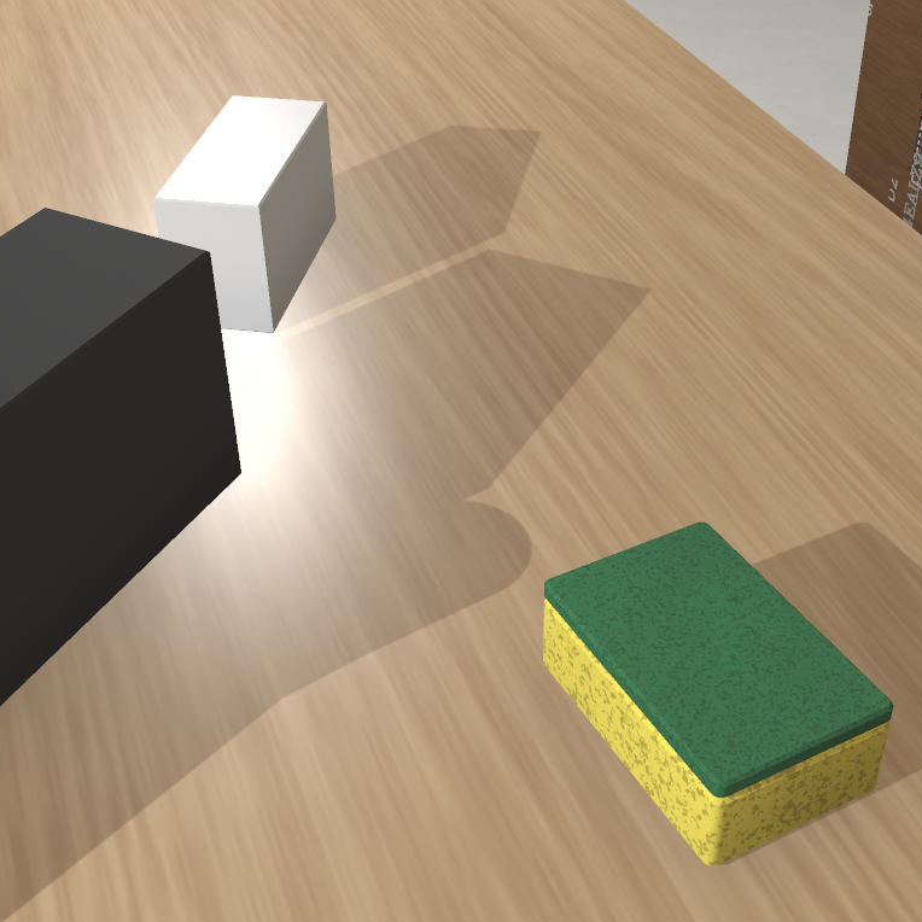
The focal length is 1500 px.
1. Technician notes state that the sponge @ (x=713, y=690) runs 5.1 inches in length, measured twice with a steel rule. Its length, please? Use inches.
5.1 inches
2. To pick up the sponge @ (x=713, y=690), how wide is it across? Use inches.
3.5 inches
